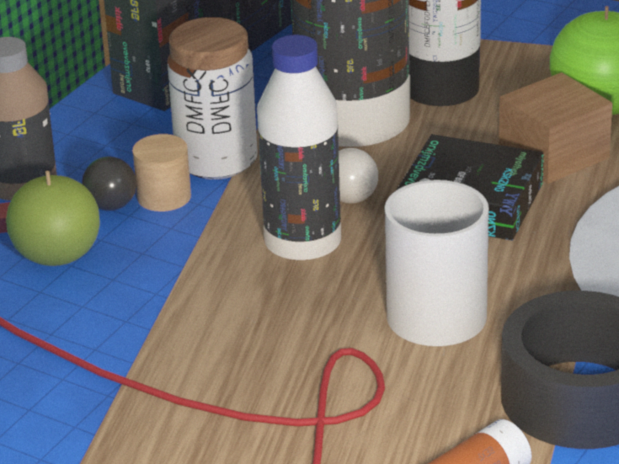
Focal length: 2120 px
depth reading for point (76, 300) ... 1.45m
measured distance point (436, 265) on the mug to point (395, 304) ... 0.05m
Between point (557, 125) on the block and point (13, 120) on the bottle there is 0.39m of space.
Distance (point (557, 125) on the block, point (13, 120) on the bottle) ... 0.39m
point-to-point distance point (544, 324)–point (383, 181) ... 0.25m
